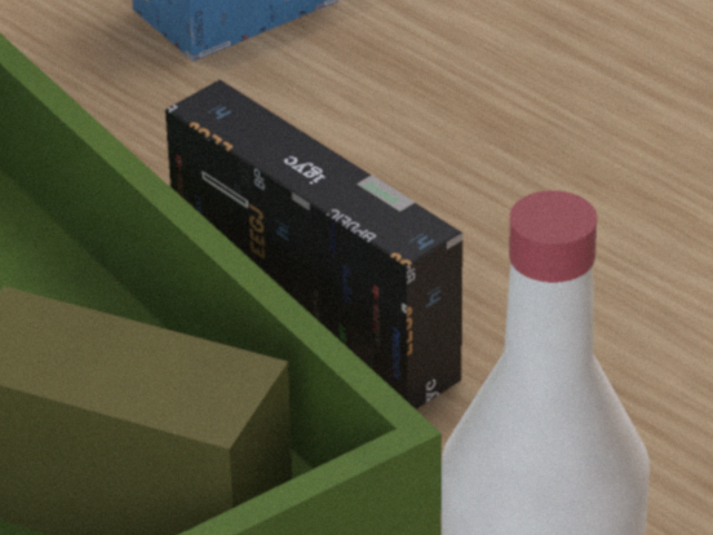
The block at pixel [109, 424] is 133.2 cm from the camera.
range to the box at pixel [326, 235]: 143.8 cm
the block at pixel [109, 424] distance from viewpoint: 133.2 cm
